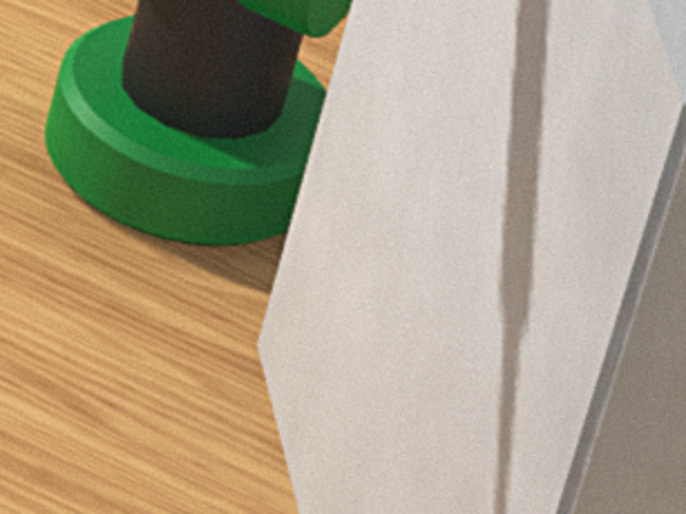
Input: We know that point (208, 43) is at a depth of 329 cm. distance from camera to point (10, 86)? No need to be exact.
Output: around 339 cm
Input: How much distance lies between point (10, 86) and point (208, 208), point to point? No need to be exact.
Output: around 13 cm
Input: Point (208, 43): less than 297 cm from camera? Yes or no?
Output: no
